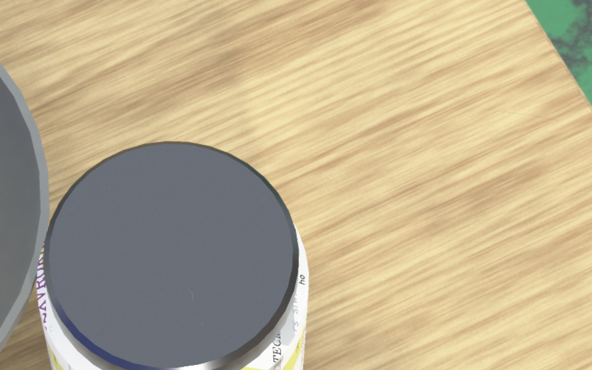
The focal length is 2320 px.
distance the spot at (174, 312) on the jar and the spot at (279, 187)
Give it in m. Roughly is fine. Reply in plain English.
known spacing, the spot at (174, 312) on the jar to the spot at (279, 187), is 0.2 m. 0.2 m, going by the figure you gave.
